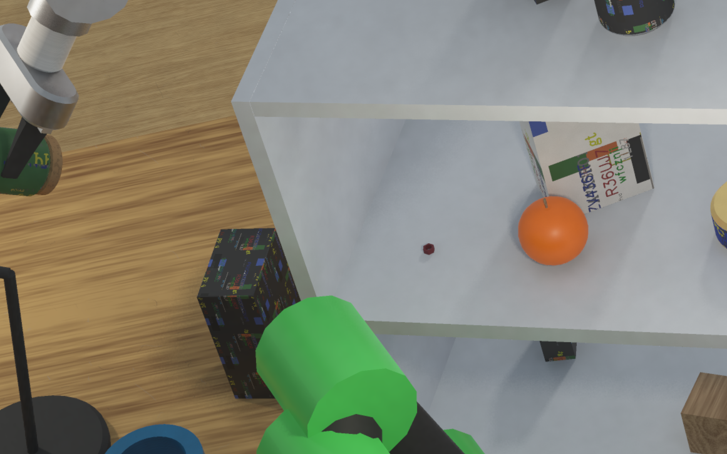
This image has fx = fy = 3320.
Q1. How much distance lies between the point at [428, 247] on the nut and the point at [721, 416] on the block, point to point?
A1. 1.1 ft

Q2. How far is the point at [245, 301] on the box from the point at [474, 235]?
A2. 1.1 ft

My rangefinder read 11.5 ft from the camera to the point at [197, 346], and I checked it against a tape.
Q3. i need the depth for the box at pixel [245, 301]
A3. 10.9 ft

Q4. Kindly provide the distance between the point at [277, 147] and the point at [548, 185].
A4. 0.9 ft

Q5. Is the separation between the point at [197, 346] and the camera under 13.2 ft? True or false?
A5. true

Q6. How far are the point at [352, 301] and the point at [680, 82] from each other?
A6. 1.5 ft

